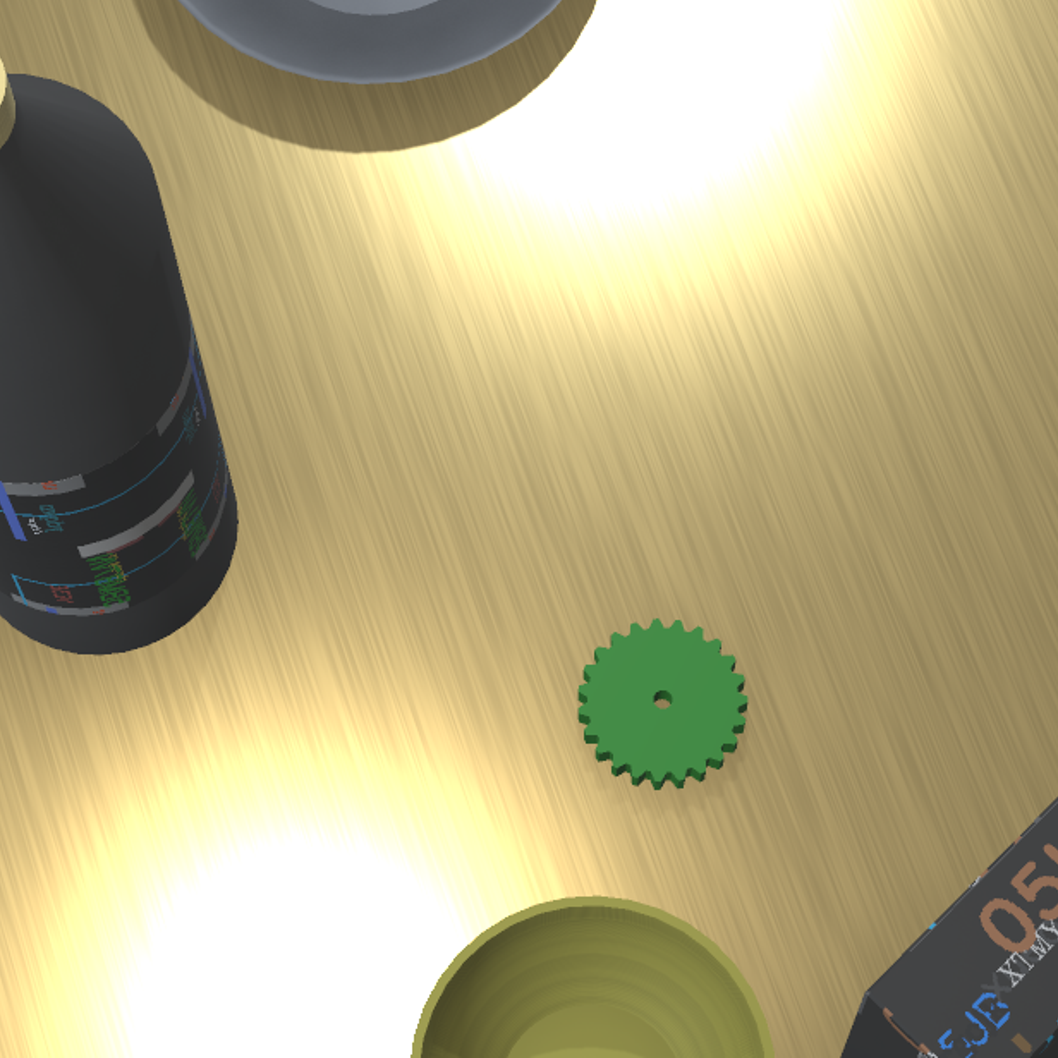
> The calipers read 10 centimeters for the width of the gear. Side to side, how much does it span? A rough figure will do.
10 centimeters
